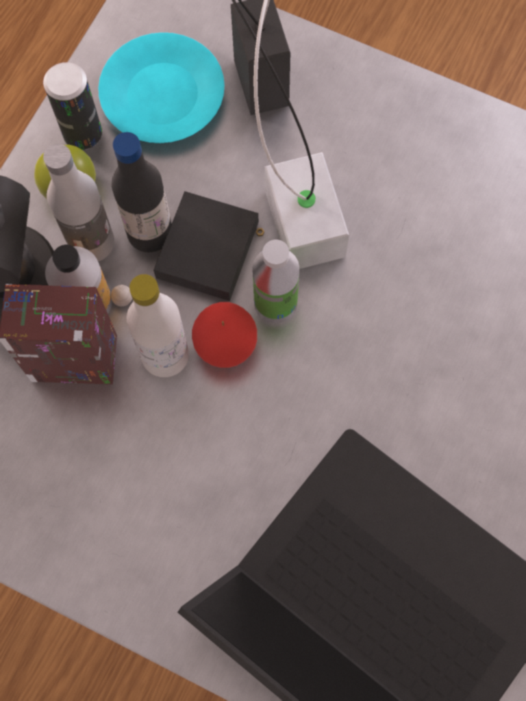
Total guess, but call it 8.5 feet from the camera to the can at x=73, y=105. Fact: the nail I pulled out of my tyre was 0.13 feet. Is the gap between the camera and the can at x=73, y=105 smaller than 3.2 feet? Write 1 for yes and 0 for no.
0
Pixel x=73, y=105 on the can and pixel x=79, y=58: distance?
0.6 feet
